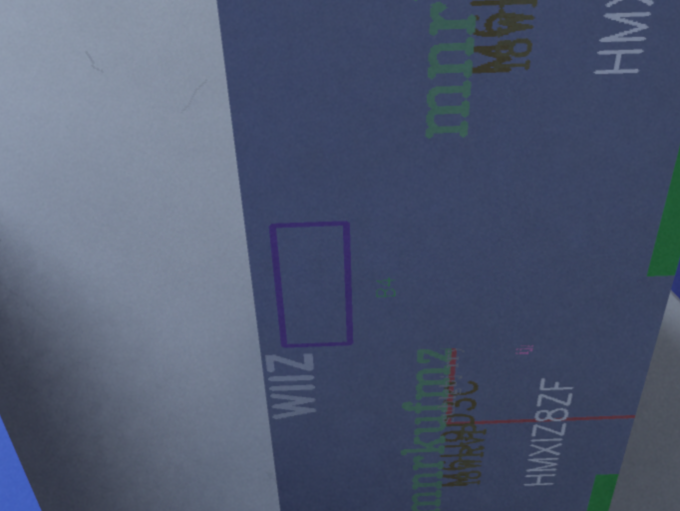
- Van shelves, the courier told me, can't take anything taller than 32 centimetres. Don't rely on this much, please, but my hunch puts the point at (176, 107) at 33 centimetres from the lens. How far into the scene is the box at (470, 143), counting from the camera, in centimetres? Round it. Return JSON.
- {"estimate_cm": 17}
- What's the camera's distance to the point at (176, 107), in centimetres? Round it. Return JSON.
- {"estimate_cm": 37}
